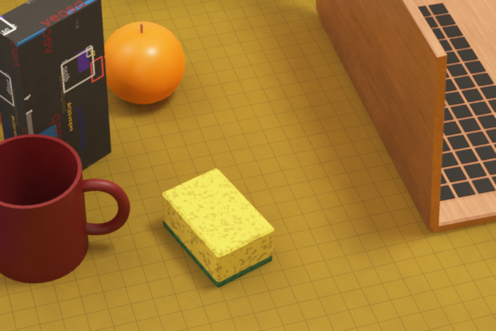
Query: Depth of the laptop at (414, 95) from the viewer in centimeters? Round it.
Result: 100
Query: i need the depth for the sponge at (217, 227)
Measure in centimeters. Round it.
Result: 100
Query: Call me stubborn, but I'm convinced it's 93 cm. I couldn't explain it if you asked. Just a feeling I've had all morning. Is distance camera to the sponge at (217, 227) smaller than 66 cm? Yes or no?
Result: No.
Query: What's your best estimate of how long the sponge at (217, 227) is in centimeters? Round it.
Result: 9
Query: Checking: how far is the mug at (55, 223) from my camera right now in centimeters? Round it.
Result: 97
